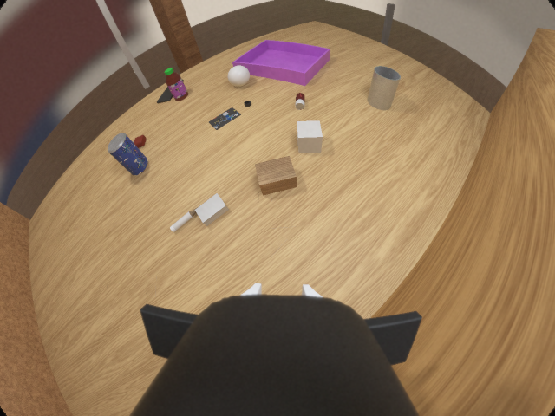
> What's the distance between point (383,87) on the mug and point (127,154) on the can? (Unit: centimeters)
69.7 cm
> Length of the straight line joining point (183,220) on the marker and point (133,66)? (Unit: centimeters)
255.5 cm
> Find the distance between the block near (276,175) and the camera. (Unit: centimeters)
41.2 cm
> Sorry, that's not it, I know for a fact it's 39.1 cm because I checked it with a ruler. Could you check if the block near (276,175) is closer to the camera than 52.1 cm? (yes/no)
yes
